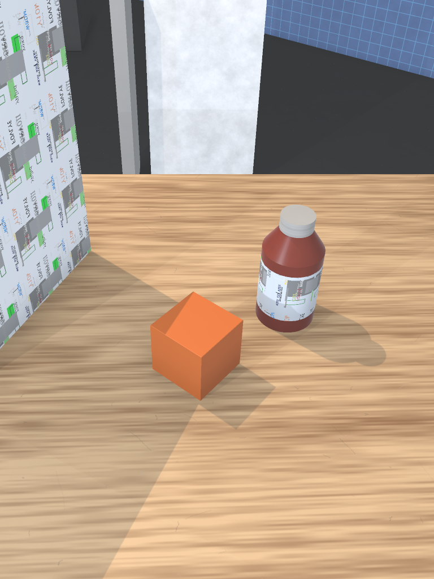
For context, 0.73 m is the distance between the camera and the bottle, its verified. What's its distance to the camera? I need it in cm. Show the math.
Distance from the camera ≈ 73.0 cm (your figure)
Answer: 73.0 cm
